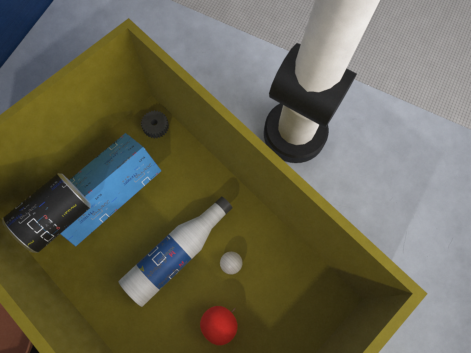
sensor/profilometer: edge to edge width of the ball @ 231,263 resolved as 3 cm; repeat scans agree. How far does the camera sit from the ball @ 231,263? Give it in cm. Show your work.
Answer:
Actual size ≈ 3.0 cm, as given
Endpoints: (223, 255), (238, 270)
Size in pixels = √((238 - 223)² + (270 - 255)²) = 21 px
Focal length ≈ 420 px
Distance = focal length · actual size / size in pixels = 420 · 3.0 / 21 = 60.0 cm
